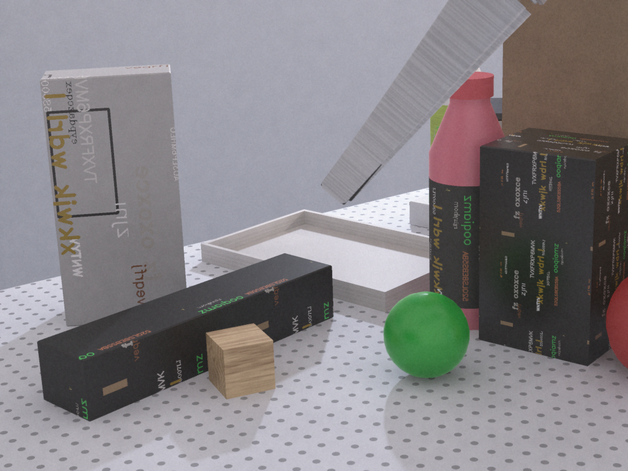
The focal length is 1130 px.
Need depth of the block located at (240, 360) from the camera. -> about 655 millimeters
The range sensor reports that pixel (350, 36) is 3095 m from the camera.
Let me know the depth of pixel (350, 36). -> That 3095 m doesn't fit this picture. I'd estimate 3095 millimeters.
